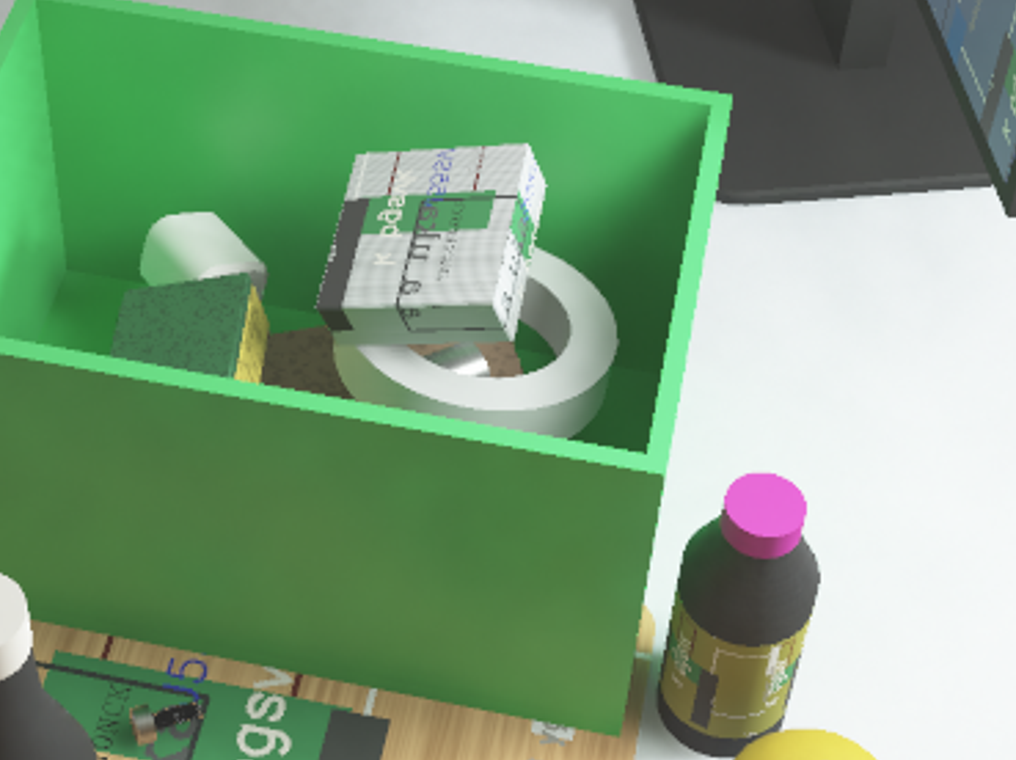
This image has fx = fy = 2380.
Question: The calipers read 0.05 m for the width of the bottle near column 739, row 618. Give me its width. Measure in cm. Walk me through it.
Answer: Actual size: about 5.0 cm (from the question)
There's nothing to calculate: the width is 5.0 cm.
